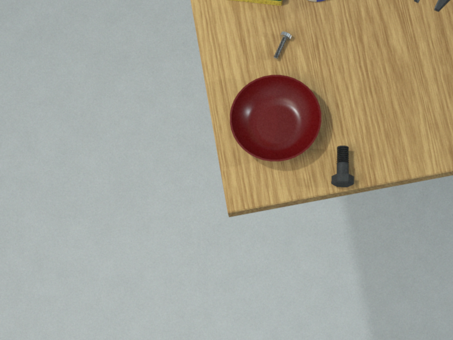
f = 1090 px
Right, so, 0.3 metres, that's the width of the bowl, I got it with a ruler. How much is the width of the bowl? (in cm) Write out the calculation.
Real size = 30.0 cm (from the question)
There's nothing to calculate: the width is 30.0 cm.
